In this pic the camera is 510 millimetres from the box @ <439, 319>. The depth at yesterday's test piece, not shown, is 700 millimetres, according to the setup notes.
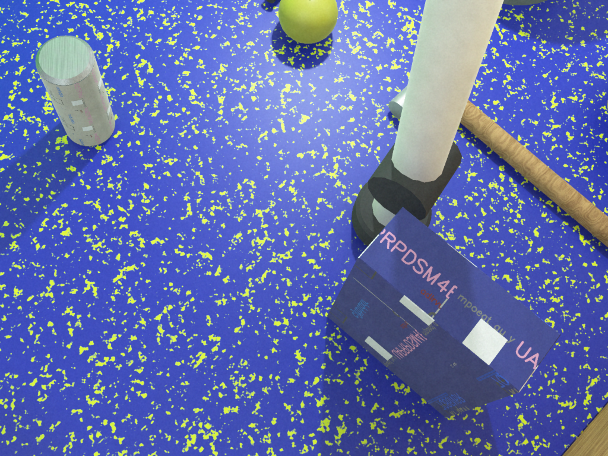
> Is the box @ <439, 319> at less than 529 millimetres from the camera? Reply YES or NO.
YES
